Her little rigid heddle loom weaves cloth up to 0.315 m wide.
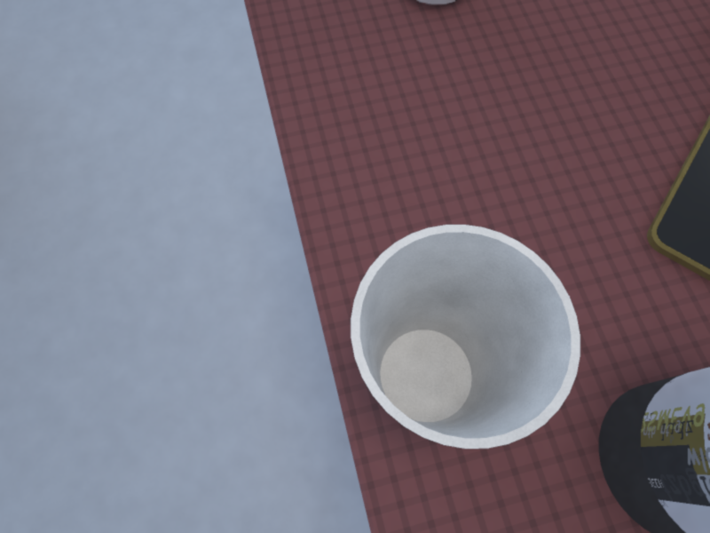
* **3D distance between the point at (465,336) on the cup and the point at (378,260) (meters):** 0.098
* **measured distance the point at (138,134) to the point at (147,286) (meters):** 0.427
